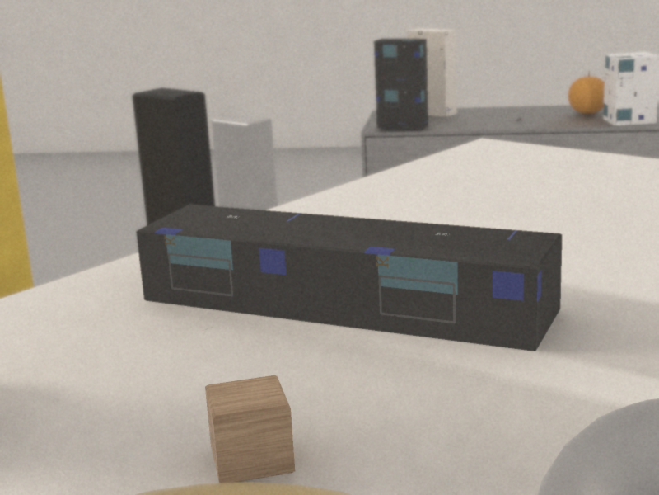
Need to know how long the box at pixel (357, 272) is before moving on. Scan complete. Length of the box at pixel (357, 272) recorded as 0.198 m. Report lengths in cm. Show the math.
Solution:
Physical size = 19.8 cm (your figure)
There's nothing to calculate: the length is 19.8 cm.
